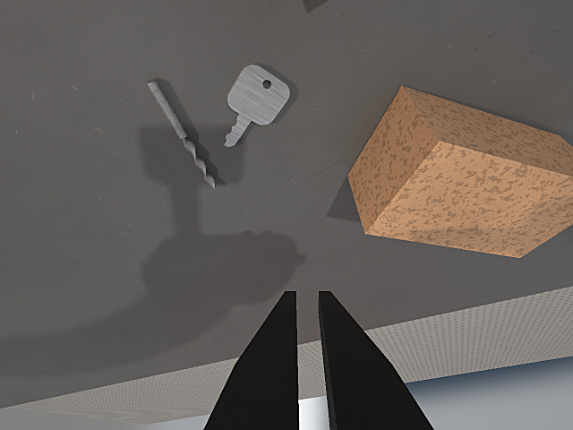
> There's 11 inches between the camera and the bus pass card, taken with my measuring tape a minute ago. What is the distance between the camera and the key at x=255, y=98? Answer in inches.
5.4 inches.
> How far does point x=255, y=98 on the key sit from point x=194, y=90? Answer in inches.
1.1 inches.
